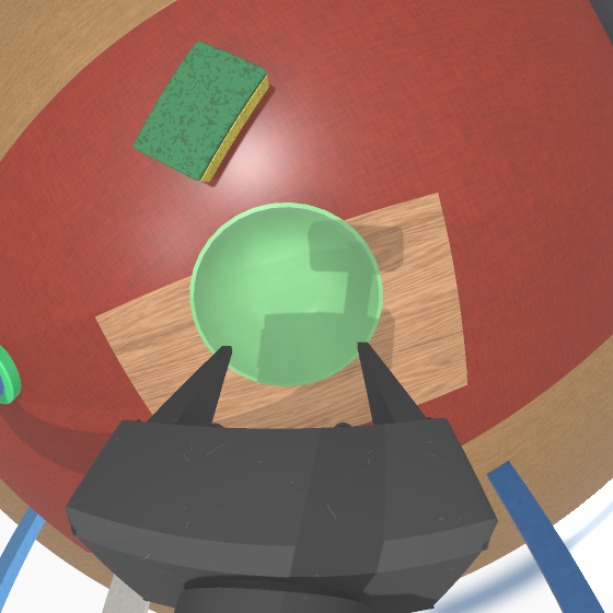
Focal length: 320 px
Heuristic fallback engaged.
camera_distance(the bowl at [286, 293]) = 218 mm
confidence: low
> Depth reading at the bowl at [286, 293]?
Around 263 mm
